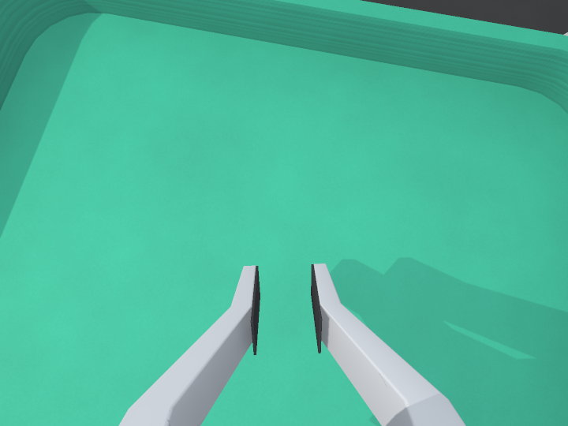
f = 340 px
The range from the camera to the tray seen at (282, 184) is 15 centimeters.
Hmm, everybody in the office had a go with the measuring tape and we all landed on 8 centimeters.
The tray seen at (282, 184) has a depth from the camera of 8 centimeters.
